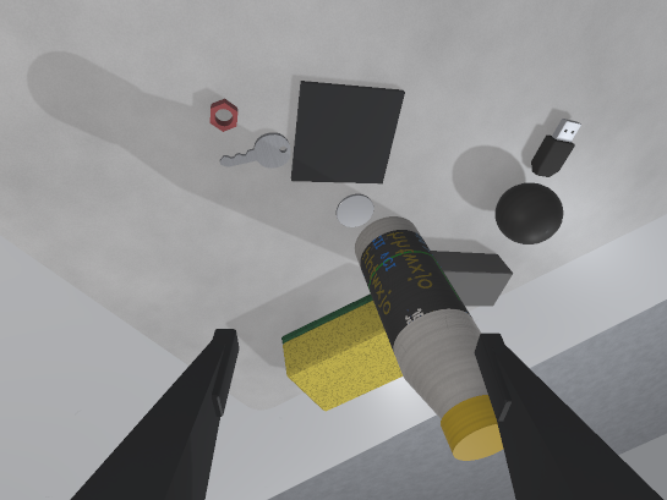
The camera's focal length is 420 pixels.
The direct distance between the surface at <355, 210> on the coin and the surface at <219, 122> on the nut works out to 9.7cm.
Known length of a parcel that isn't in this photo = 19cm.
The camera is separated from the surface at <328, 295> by 30.4cm.
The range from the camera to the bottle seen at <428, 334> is 19.9cm.
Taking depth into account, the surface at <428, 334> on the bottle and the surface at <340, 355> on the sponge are 10.6cm apart.
